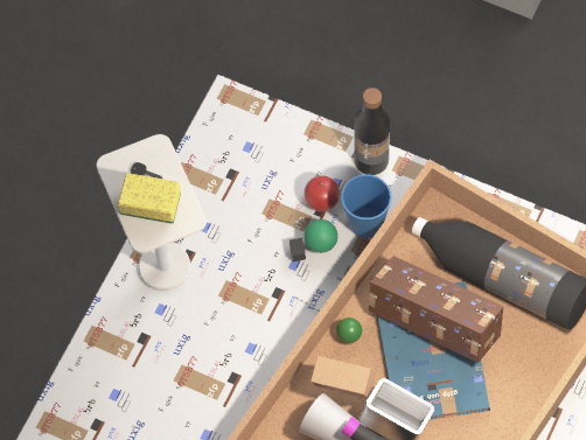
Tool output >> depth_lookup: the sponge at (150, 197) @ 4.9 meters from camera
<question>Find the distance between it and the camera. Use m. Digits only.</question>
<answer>4.9</answer>
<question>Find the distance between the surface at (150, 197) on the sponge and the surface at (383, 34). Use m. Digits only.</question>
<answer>2.3</answer>
